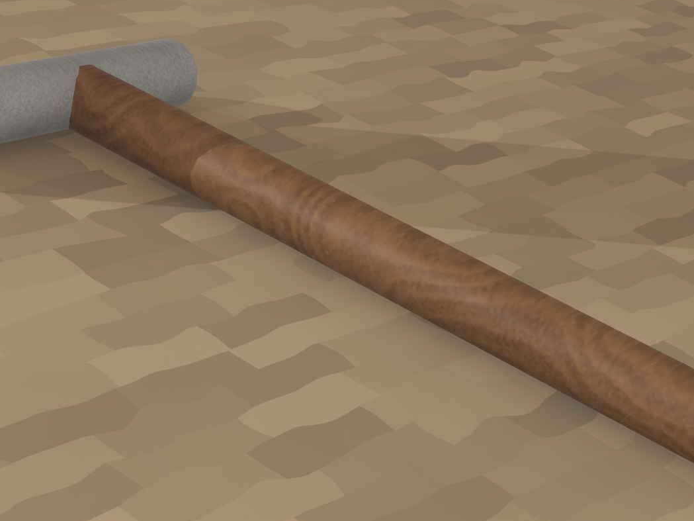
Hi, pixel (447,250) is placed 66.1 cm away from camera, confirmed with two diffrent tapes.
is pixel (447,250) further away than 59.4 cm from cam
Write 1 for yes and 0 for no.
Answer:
1
